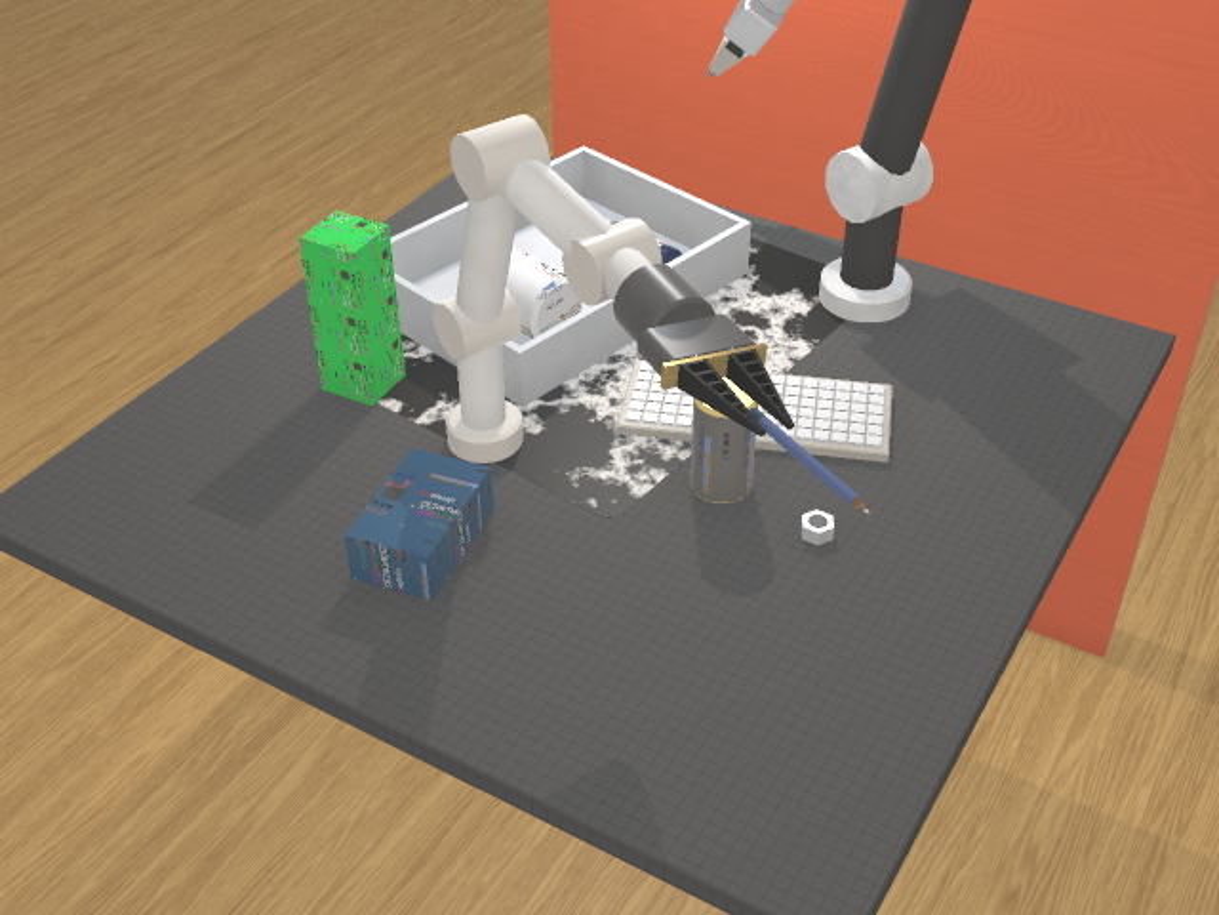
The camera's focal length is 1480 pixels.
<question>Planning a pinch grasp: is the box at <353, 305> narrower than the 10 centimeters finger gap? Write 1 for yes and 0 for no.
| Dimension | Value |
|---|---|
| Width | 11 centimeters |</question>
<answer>0.</answer>
